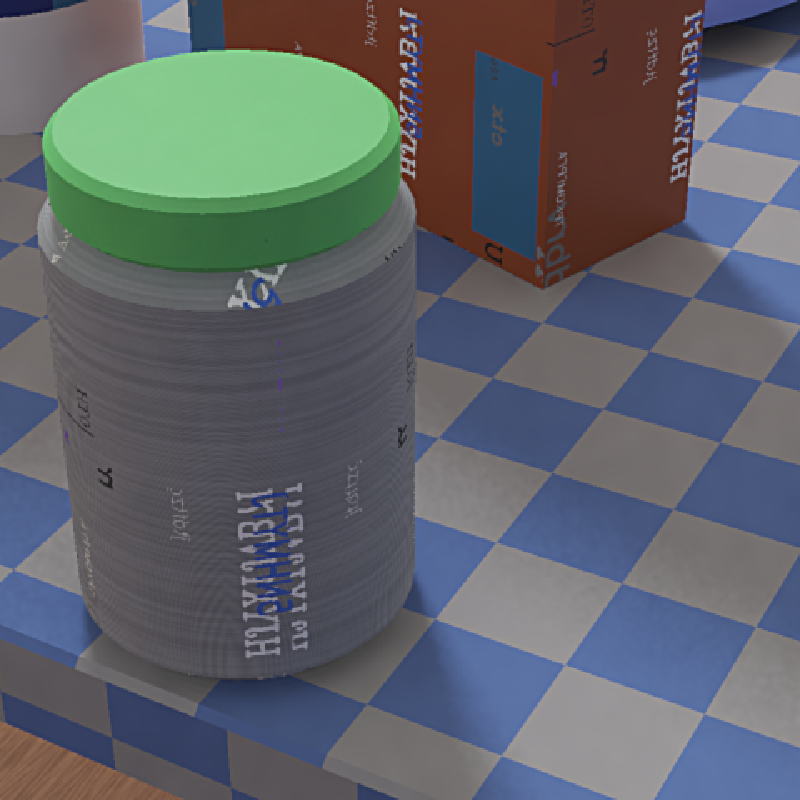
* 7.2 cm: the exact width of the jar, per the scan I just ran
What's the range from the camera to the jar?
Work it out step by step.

True span = 7.2 cm, as given
Endpoints: (54, 365), (414, 365)
Apparent span = 414 - 54 = 360 px
Focal length: about 1910 px
Depth = focal length * true span / apparent span = 1910 * 7.2 / 360 = 38.2 cm
